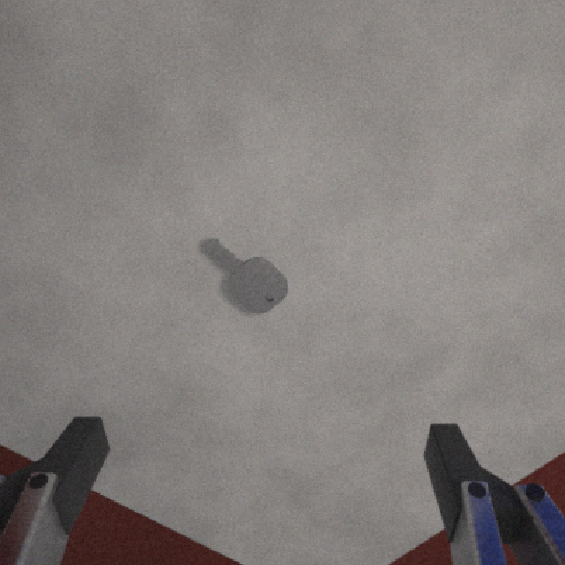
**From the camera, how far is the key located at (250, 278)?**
22 centimeters.

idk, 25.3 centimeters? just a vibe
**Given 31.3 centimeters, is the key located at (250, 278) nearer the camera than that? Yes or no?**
Yes.

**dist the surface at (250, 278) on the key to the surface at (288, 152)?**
5.9 centimeters.

